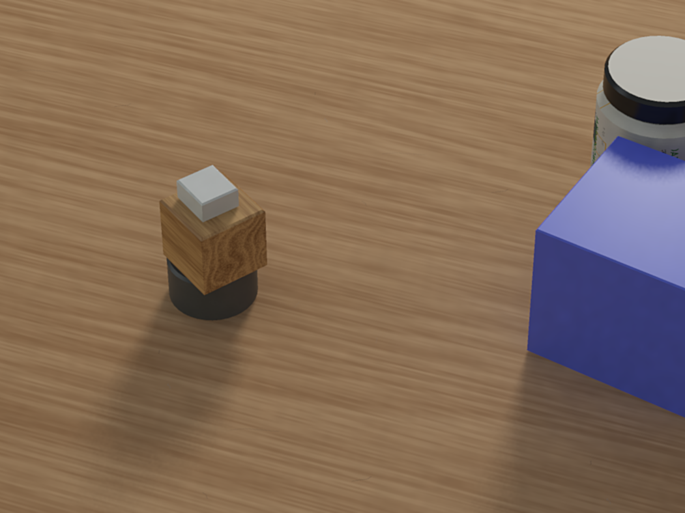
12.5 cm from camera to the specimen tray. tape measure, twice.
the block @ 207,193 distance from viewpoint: 111.6 cm
